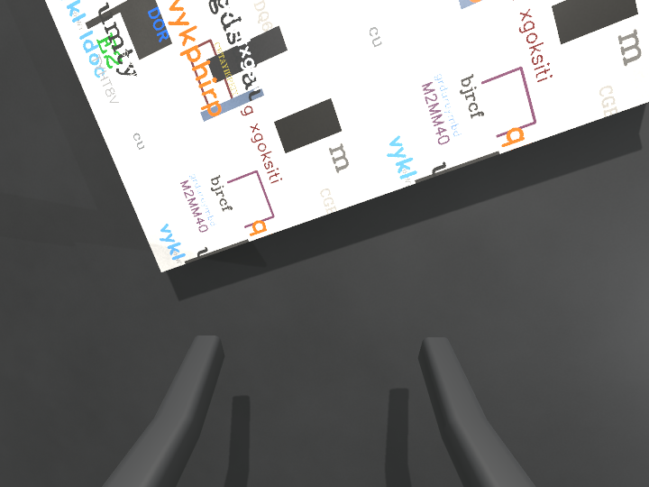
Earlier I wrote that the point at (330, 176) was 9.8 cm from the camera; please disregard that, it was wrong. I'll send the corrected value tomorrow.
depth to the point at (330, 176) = 13.6 cm.
